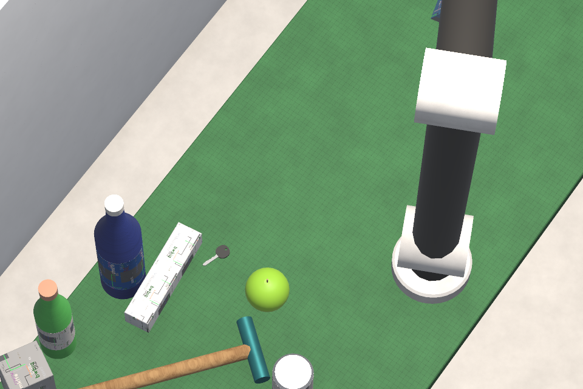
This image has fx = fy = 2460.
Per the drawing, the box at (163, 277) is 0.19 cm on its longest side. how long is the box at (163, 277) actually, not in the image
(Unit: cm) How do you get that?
0.19 cm can't be right, so I'll go by the picture.
Depth ≈ 407.7 cm
Edge pixels: (134, 325), (192, 229)
Apparent size = sqrt((192 - 134)^2 + (325 - 229)^2) = 112 px
True size = depth * apparent size / focal length = 407.7 * 112 / 2460 = 18.6 cm
